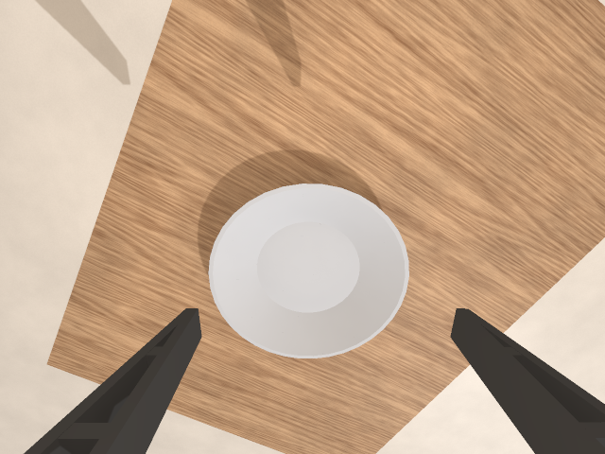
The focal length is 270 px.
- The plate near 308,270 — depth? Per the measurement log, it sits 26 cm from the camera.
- Depth: 26 cm.
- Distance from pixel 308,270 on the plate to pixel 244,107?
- Straight line: 15.3 cm.
